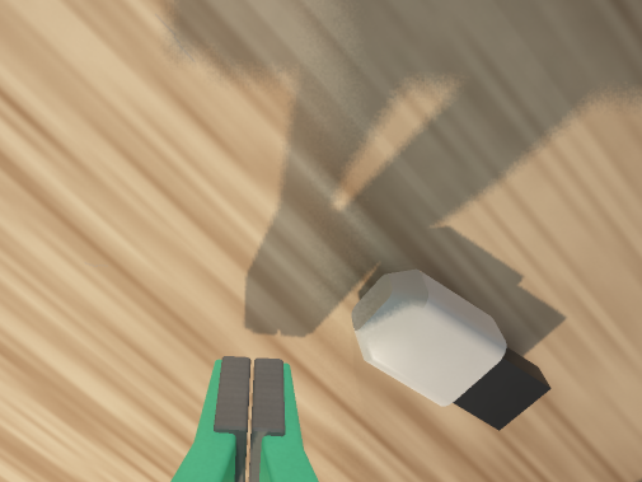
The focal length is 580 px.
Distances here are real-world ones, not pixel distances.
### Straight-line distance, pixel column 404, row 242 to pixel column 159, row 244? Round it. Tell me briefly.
My estimate is 6 cm.

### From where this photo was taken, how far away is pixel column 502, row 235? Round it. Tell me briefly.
14 cm, roughly.

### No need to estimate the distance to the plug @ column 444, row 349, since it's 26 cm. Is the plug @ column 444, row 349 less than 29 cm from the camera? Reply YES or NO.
YES.

